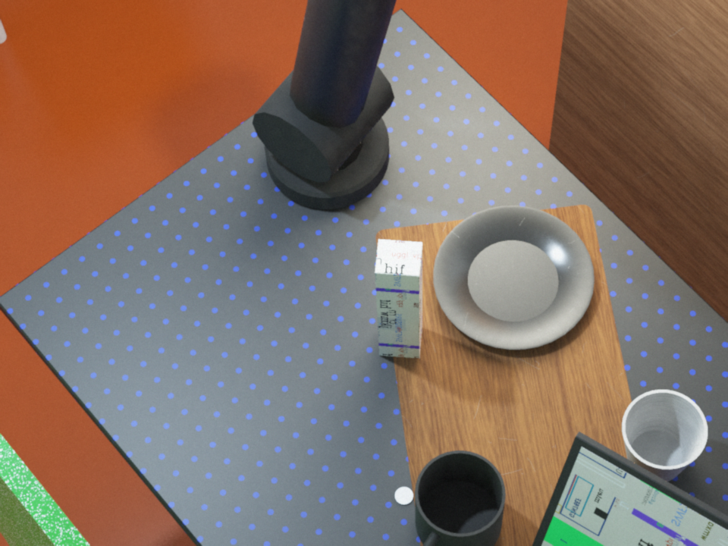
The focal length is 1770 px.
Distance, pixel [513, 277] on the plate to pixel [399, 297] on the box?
around 0.21 m

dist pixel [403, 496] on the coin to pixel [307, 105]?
around 0.42 m

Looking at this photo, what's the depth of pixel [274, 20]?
around 3.07 m

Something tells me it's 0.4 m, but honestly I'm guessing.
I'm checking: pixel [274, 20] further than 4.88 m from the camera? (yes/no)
no

